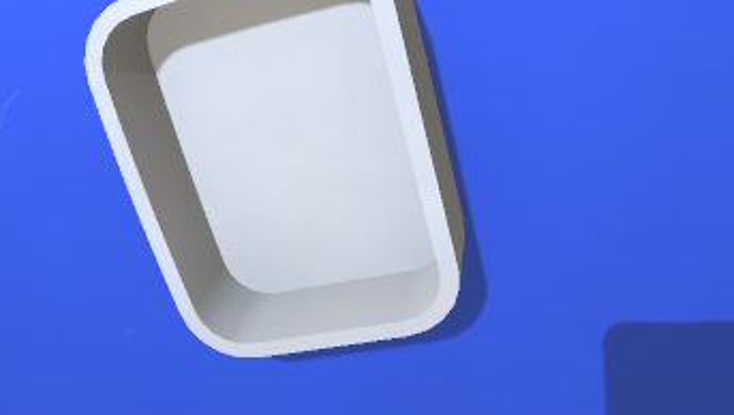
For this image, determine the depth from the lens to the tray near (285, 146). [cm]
about 26.9 centimeters
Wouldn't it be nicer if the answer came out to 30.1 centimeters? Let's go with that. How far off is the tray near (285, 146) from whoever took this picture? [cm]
about 26.9 centimeters
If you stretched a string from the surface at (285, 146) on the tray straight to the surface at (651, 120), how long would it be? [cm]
about 12.9 centimeters
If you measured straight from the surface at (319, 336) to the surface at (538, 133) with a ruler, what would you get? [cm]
about 10.4 centimeters
